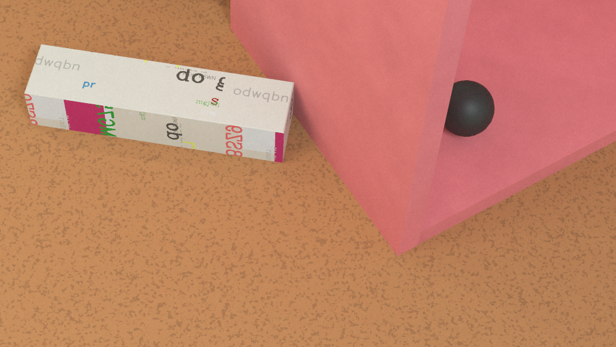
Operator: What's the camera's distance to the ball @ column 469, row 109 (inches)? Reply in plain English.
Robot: The camera sees the ball @ column 469, row 109 at a depth of 35.7 in.
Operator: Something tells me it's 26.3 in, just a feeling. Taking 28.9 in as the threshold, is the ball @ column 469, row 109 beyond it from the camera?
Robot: Yes.
